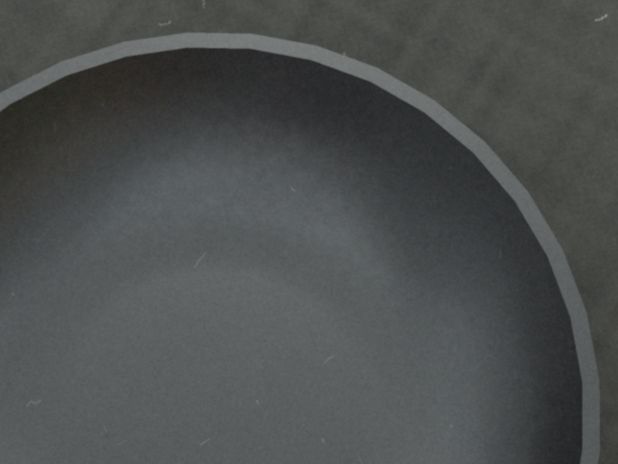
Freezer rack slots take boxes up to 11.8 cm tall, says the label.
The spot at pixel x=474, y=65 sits 37.6 cm from the camera.
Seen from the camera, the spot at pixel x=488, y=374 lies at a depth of 34.8 cm.
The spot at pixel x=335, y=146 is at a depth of 35.8 cm.
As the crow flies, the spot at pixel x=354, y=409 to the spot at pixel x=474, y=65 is 7.4 cm.
